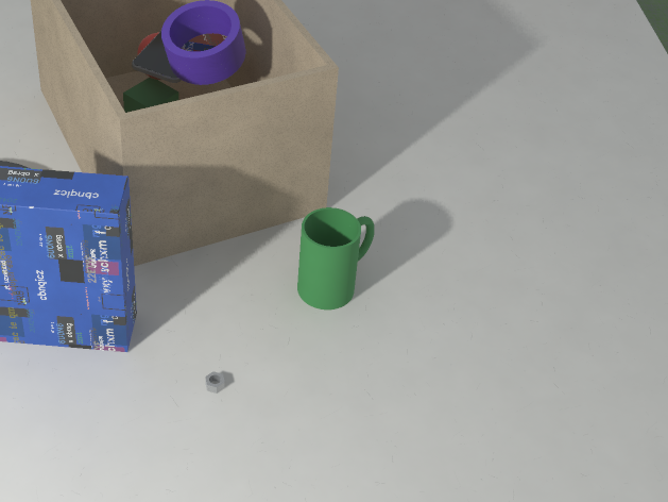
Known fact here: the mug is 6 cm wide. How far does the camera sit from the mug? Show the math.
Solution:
Real size ≈ 6.0 cm (as stated)
Edges: (299, 250), (356, 266)
Size in pixels = √((356 - 299)² + (266 - 250)²) = 59 px
Focal length ≈ 1140 px
Depth = focal length × real size / size in pixels = 1140 × 6.0 / 59 = 115.9 cm
